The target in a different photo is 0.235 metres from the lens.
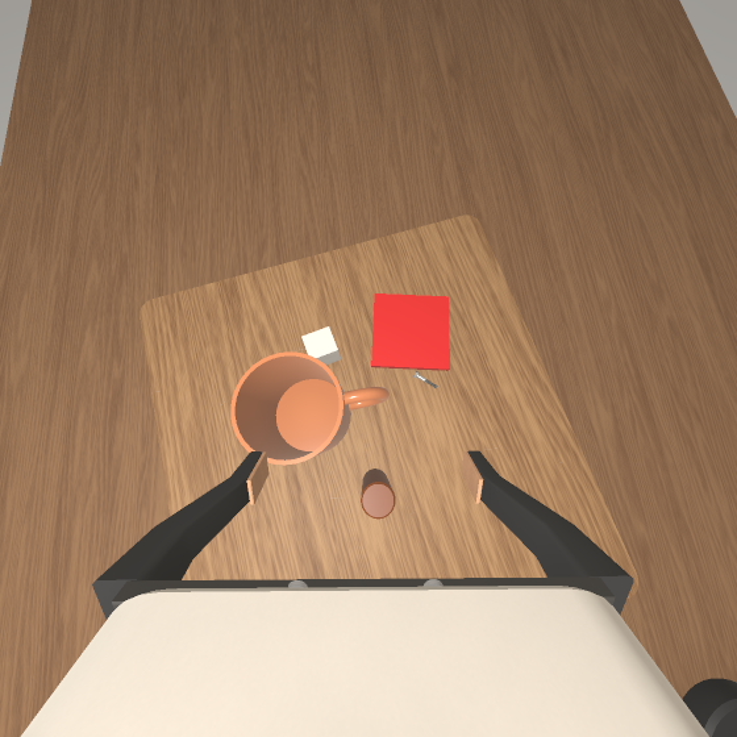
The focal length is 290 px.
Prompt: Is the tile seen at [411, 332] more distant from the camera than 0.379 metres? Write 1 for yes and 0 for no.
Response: 0

